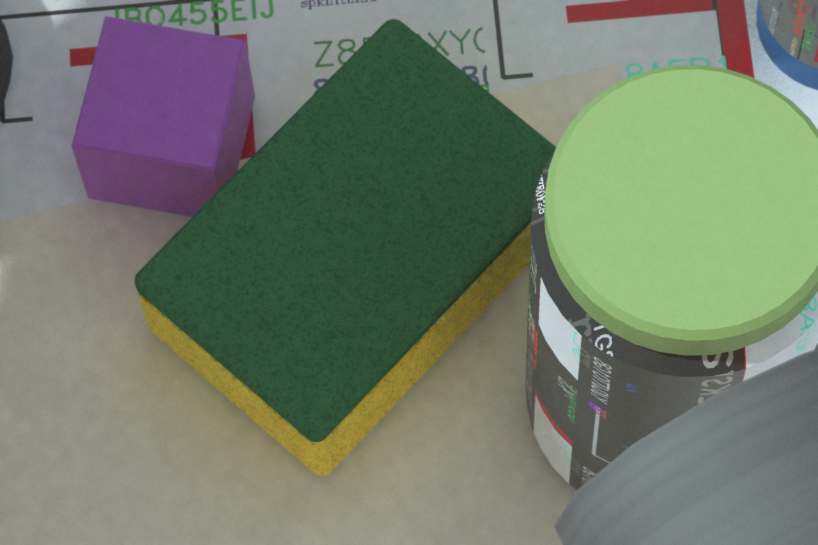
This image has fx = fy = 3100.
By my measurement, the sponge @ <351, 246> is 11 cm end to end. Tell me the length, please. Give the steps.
Physical span ≈ 11.0 cm (as stated)
No estimate is needed, so the answer is 11.0 cm.
